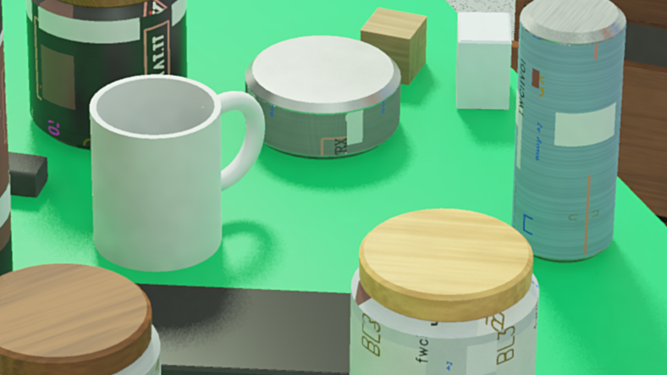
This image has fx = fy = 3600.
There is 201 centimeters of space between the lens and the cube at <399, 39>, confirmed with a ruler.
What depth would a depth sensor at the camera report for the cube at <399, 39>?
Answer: 201 centimeters
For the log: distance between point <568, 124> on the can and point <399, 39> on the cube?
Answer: 22 centimeters
